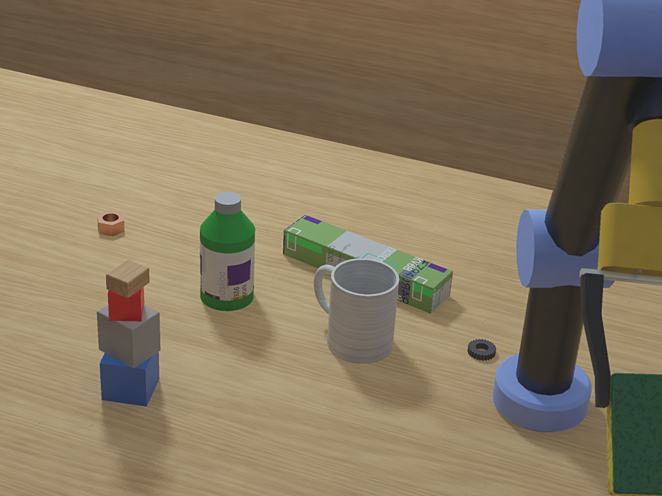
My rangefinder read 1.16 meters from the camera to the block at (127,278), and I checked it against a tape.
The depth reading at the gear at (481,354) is 1.31 meters.
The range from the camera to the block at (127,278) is 1.16 meters.
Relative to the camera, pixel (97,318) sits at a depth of 1.2 meters.
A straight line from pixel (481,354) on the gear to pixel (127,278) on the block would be 0.38 meters long.
